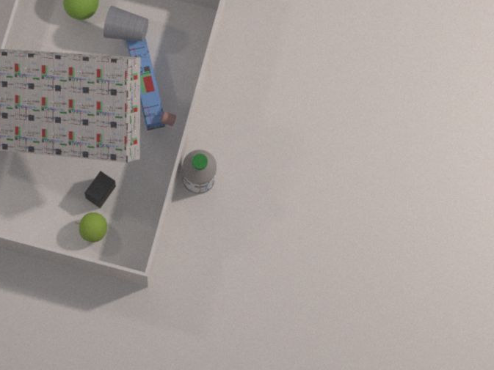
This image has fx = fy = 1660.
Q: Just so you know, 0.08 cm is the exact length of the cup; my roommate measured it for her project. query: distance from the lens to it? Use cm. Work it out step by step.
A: 0.08 cm can't be right, so I'll go by the picture.
True span ≈ 8.5 cm
Edge pixels: (105, 21), (146, 29)
Span in pixels = √((146 - 105)² + (29 - 21)²) = 42 px
Distance from the camera = focal length × true span / span in pixels = 1660 × 8.5 / 42 = 336.0 cm
